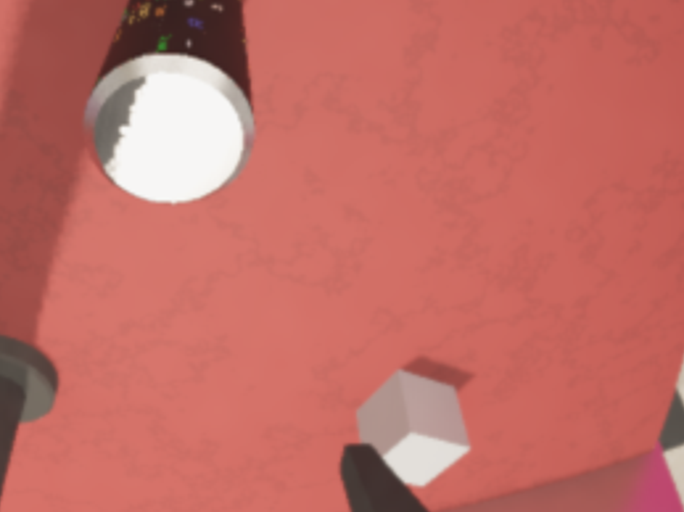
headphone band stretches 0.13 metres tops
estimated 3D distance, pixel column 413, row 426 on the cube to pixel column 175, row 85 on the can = 0.33 metres
